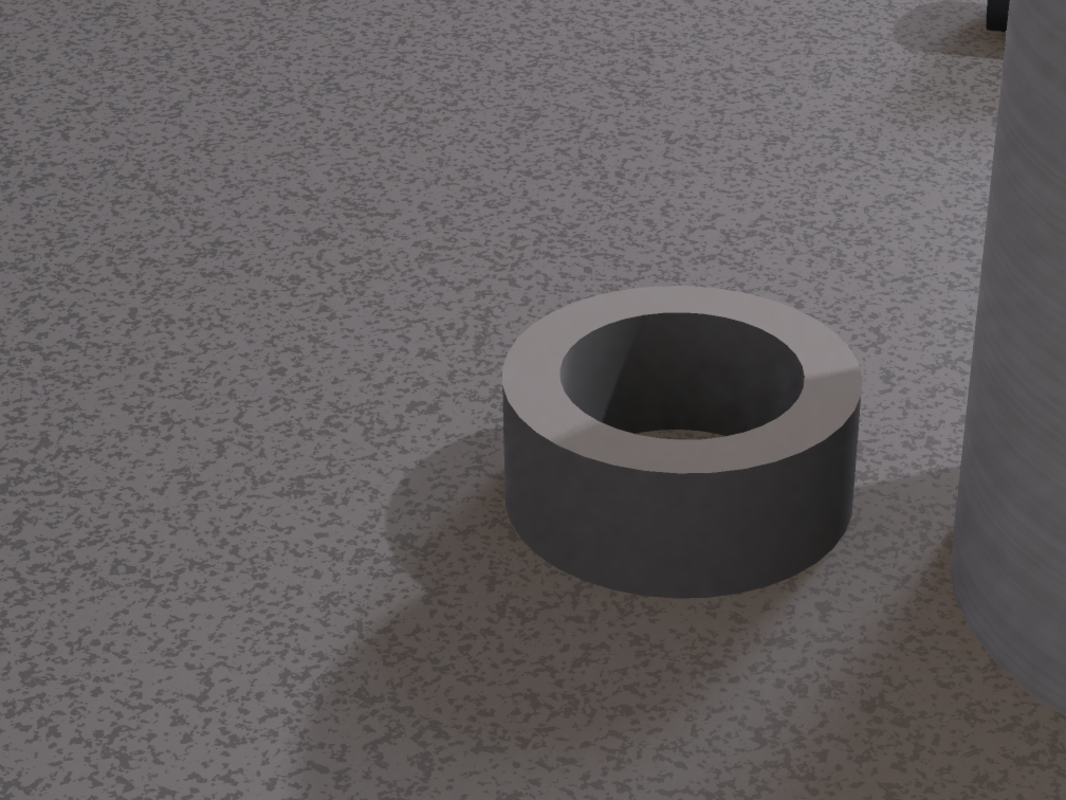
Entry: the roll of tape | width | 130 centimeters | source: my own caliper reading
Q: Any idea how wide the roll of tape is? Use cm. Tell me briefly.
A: 130 centimeters can't be right. It looks like about 4.5 centimeters.
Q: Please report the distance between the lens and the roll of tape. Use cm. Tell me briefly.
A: 27.6 centimeters from the camera.
